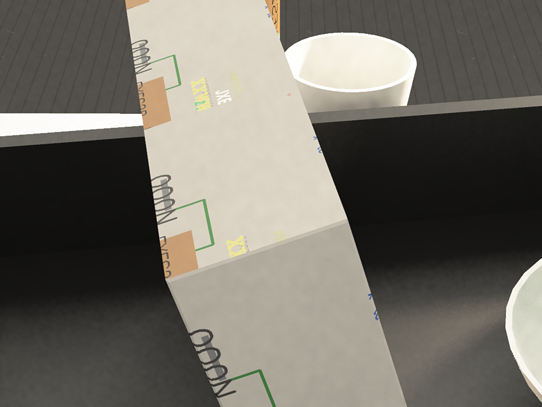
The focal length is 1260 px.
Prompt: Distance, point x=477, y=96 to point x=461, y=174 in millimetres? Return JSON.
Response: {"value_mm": 1954}

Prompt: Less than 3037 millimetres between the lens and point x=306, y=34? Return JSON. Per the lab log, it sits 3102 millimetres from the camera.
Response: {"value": false}

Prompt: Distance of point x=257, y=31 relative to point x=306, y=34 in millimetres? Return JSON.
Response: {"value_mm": 2616}

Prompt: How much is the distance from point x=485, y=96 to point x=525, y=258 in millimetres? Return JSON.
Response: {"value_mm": 2099}

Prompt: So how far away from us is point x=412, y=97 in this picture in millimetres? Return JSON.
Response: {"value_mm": 2821}

